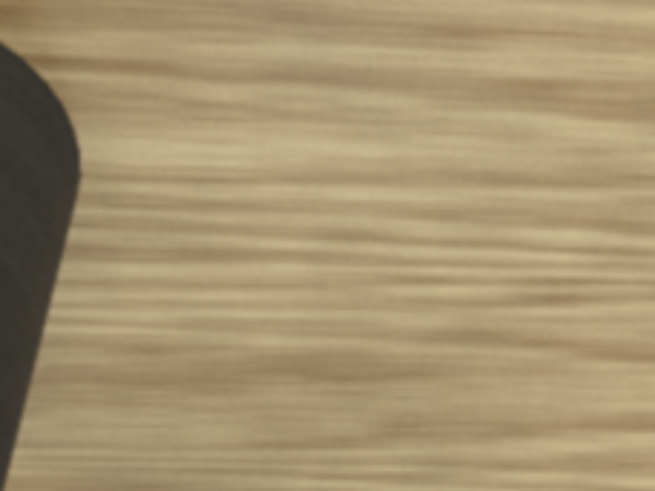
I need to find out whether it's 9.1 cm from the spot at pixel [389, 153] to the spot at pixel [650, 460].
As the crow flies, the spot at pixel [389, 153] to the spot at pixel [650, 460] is 11.8 cm.
